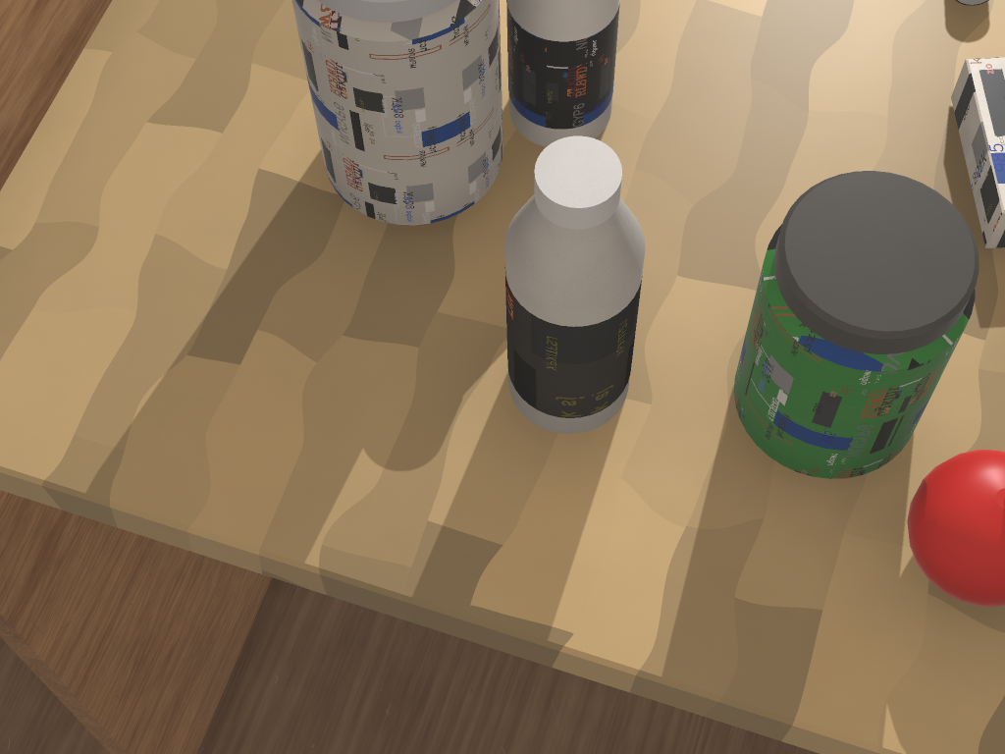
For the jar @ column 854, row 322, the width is 75 mm.
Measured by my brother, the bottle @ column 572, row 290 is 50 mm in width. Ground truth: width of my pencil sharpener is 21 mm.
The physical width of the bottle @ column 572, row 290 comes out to 50 mm.
